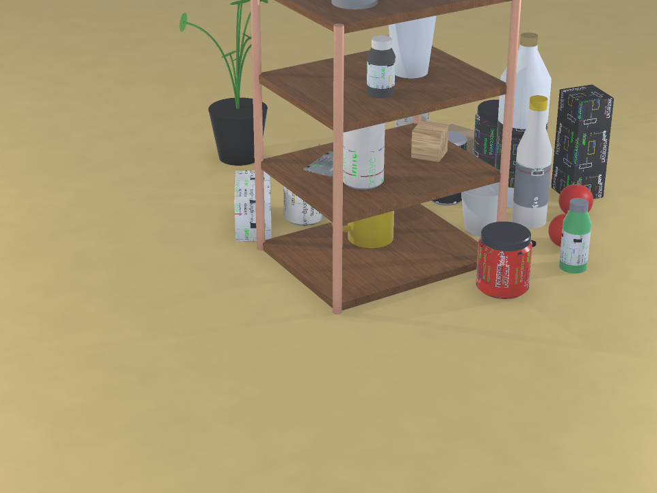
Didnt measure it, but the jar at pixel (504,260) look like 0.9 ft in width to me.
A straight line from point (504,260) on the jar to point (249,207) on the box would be 1.5 ft long.
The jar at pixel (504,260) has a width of 0.3 ft.
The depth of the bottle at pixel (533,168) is 7.6 ft.
